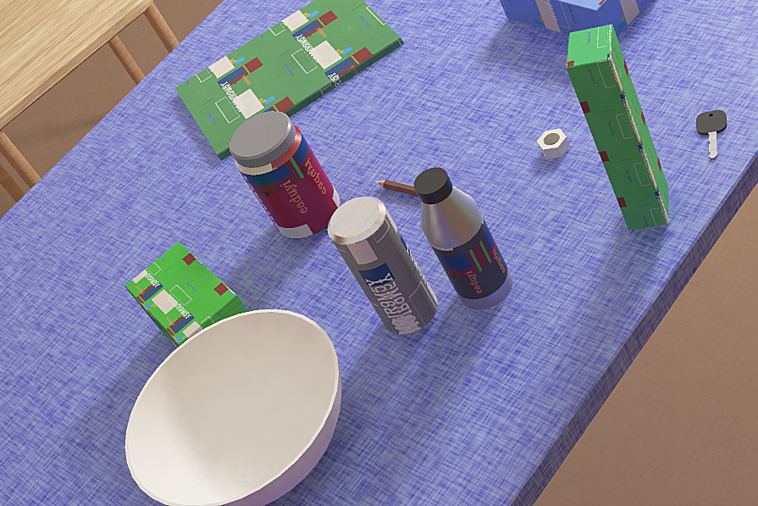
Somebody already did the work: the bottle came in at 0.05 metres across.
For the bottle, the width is 0.05 metres.
